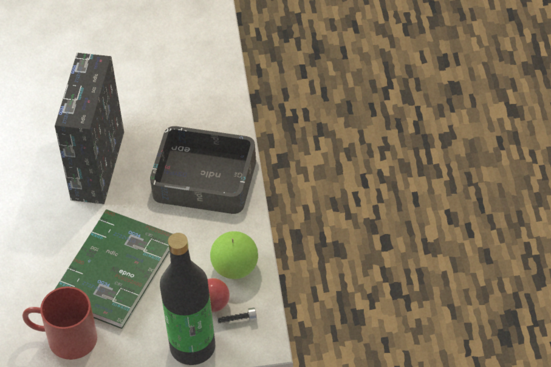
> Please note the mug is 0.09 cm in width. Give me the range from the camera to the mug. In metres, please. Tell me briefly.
I'd estimate 3.09 m.
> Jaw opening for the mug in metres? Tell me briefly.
About 0.09 m, going by the photo. Is 0.09 cm a typo?
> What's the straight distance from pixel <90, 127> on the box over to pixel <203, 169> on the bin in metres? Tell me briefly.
Roughly 0.28 m.
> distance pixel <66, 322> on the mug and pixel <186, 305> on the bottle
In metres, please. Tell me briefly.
About 0.29 m apart.
